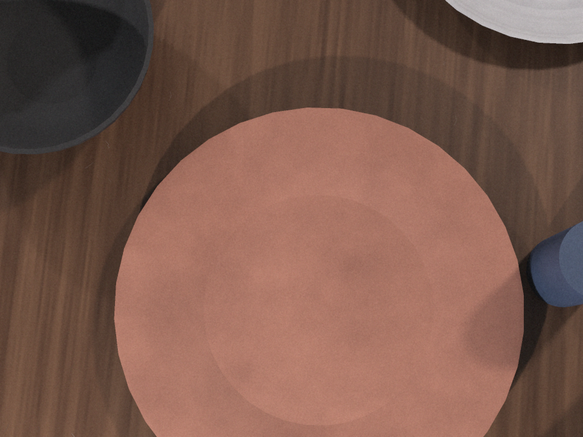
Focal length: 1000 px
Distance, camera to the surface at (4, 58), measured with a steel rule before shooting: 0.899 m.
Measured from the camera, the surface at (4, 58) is 0.899 m away.
